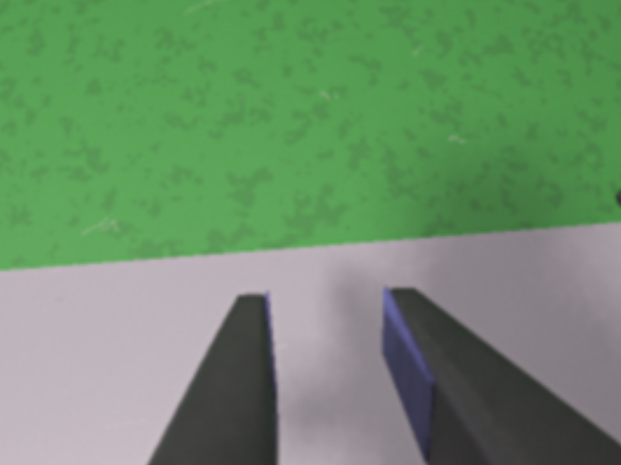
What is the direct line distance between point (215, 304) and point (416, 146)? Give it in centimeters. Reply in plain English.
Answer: That's roughly 9.5 centimetres.
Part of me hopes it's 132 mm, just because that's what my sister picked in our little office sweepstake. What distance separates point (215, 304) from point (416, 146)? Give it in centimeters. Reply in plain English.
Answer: ~9.5 centimetres
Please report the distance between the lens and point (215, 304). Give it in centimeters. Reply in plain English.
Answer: Estimated at 23.7 centimetres.
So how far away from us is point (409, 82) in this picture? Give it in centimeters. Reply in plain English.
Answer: 27.6 centimetres.
